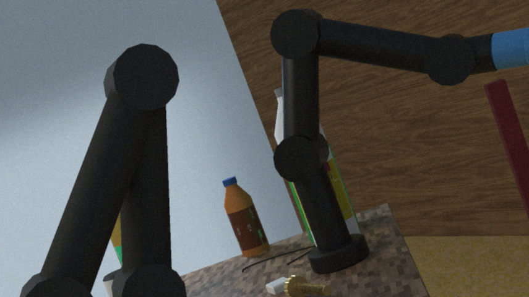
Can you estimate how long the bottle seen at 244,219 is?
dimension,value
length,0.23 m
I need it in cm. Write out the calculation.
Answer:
True span: about 23.0 cm, as given
Answer: 23.0 cm
